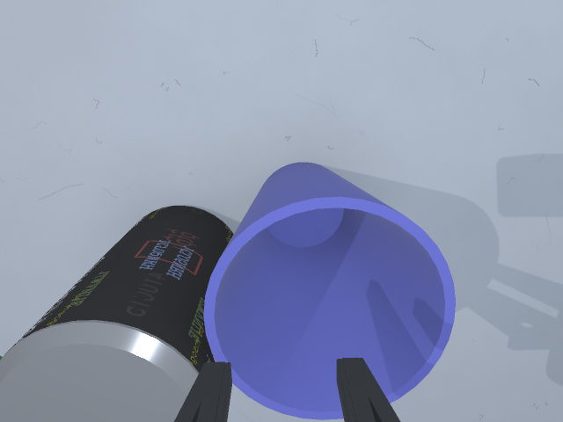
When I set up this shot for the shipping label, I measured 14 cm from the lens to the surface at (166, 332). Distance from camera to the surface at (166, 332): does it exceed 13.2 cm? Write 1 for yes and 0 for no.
1
